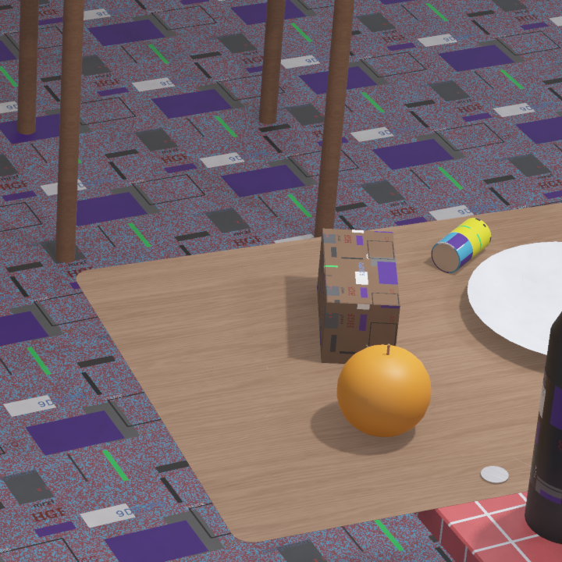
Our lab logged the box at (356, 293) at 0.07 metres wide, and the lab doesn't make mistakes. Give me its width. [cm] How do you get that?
True span ~ 7.0 cm, as given
There's nothing to calculate: the width is 7.0 cm.
